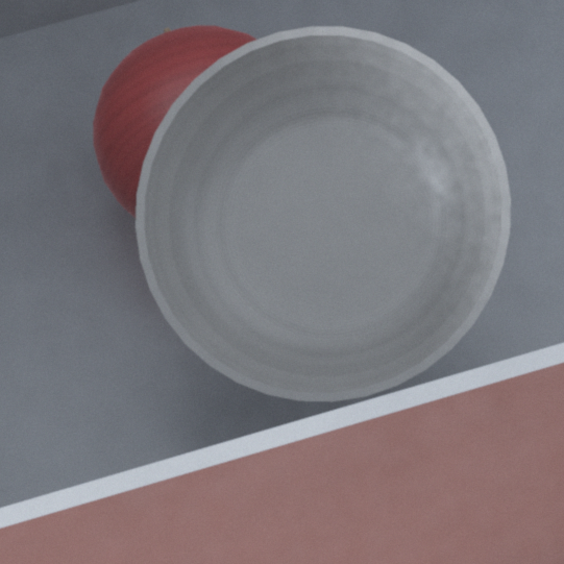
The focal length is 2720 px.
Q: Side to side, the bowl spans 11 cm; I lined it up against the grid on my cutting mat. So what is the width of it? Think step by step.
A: Real size ≈ 11.0 cm (from the question)
There's nothing to calculate: the width is 11.0 cm.
